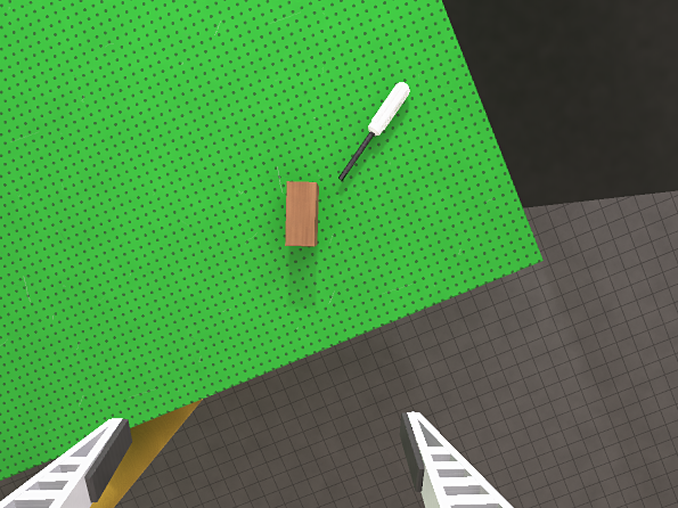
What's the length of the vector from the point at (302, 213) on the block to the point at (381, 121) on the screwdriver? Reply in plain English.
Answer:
Around 14 cm.
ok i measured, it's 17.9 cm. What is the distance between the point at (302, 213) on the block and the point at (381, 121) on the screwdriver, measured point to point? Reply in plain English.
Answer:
According to the information above, 17.9 cm.
